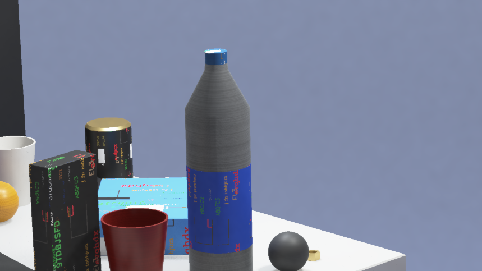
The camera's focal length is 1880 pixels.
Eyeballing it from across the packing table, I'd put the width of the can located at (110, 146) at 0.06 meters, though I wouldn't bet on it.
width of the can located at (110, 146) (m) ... 0.07
